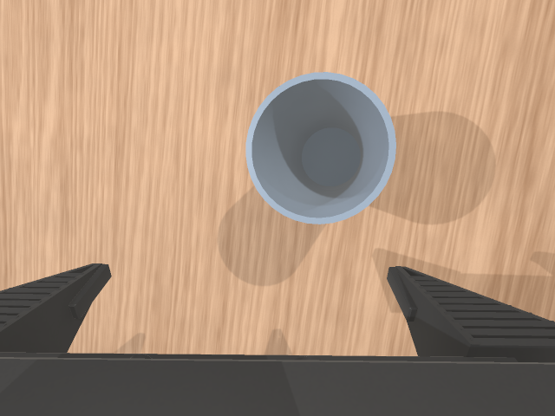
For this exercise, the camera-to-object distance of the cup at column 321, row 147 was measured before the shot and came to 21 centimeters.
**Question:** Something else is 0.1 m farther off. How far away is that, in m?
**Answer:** 0.31 m

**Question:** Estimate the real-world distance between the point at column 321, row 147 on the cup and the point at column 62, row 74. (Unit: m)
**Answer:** about 0.212 m

